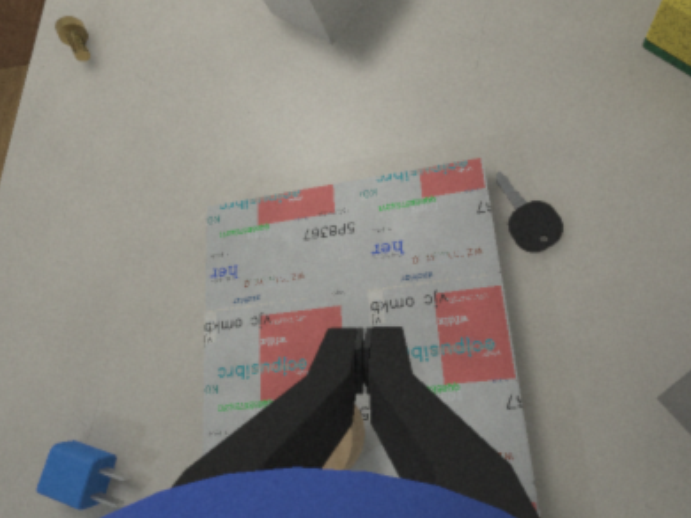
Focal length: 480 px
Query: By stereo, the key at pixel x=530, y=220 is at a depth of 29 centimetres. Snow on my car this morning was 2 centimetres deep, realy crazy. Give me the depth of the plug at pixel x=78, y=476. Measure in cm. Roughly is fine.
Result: 33
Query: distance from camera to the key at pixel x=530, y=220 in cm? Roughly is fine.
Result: 29
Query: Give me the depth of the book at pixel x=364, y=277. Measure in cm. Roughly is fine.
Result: 30
